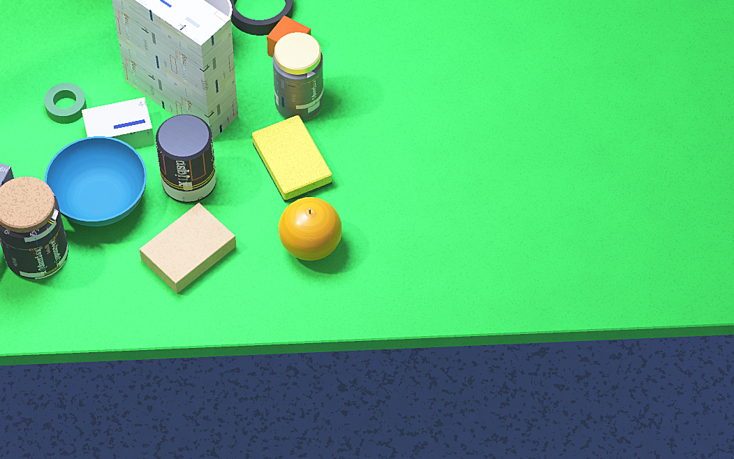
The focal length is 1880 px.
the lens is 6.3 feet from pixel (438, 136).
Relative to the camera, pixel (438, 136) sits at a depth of 6.3 feet.
